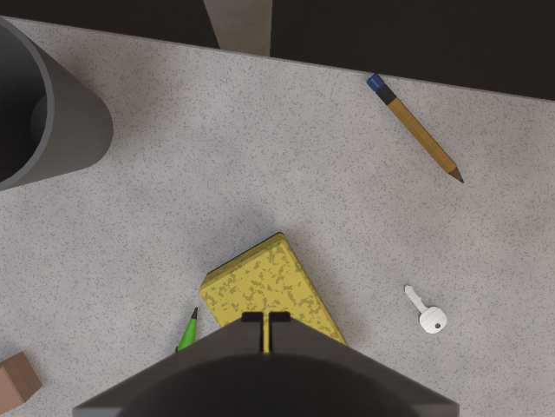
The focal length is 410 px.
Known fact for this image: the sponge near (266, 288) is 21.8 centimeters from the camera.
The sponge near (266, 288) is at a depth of 21.8 centimeters.
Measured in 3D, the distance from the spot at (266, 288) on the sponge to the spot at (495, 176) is 15.5 centimeters.
